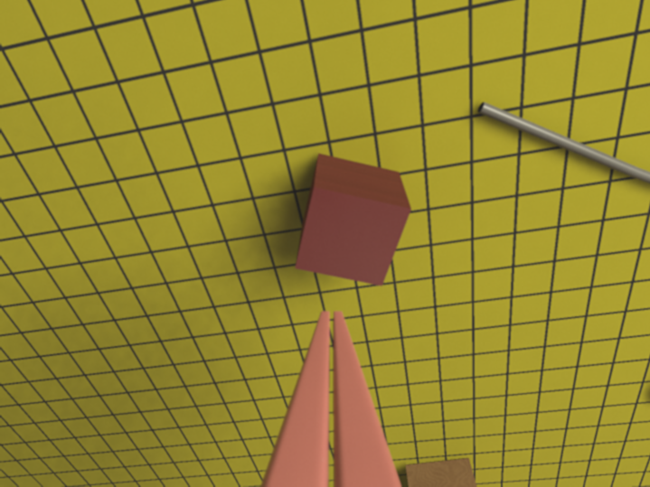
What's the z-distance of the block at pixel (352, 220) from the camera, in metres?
0.152
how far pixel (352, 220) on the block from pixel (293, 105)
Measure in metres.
0.055
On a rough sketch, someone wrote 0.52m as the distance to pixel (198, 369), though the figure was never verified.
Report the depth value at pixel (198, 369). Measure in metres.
0.249
